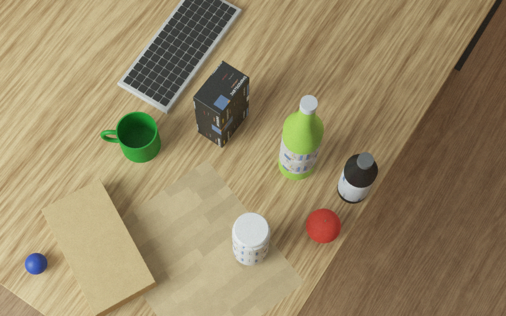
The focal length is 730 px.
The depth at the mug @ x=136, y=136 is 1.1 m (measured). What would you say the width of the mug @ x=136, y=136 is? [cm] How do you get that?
Distance = 110.0 cm (given)
Endpoints: (118, 121), (158, 152)
Span in the image = √((158 - 118)² + (152 - 121)²) = 51 px
Physical span = distance · span in the image / focal length = 110.0 · 51 / 730 = 7.7 cm
